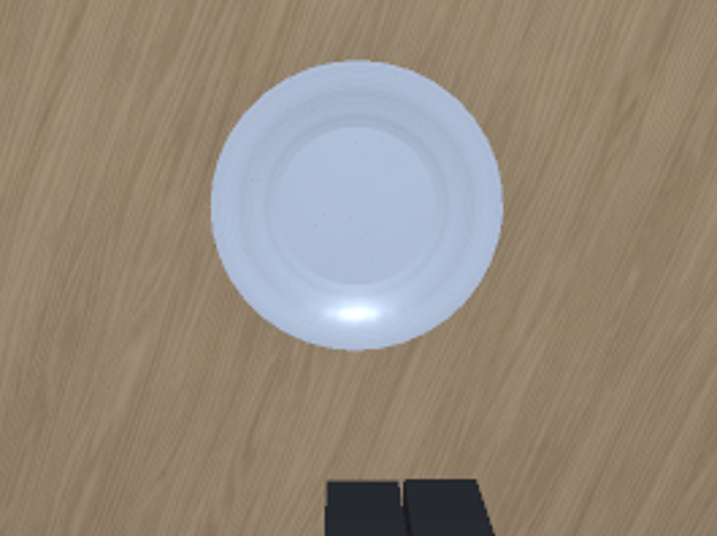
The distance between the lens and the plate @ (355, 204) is 0.42 meters.
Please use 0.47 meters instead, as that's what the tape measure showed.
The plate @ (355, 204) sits 0.47 meters from the camera.
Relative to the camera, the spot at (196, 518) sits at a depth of 0.519 meters.
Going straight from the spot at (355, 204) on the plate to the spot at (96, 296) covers 0.176 meters.
